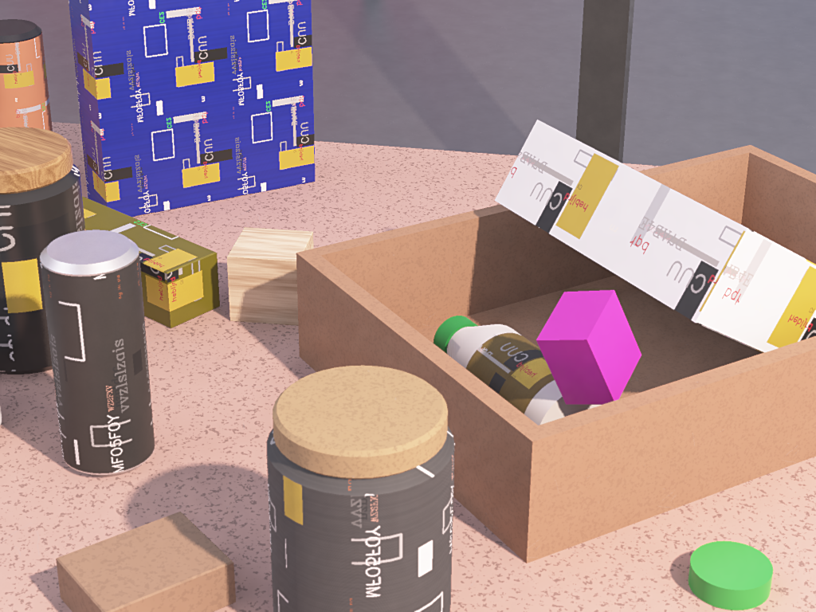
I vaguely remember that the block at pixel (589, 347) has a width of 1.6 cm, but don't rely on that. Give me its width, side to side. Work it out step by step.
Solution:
Depth ≈ 83.2 cm
Opposite edges: (547, 364), (630, 329)
Span in the image = √((630 - 547)² + (364 - 329)²) = 90 px
Focal length ≈ 1520 px
Actual span = depth × span in the image / focal length = 83.2 × 90 / 1520 = 4.9 cm
